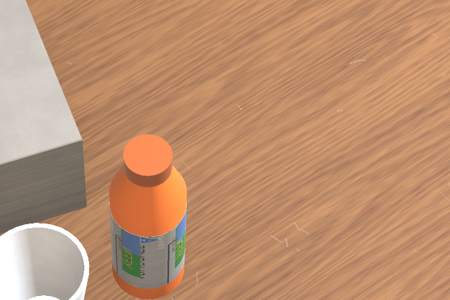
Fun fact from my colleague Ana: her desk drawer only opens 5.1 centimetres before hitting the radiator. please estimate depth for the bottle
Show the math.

True size ≈ 4.7 cm
Edges: (110, 216), (185, 216)
Size in the image = 185 − 110 = 75 px
Focal length ≈ 1580 px
Depth = focal length × true size ÷ size in the image = 1580 × 4.7 ÷ 75 = 99.0 cm
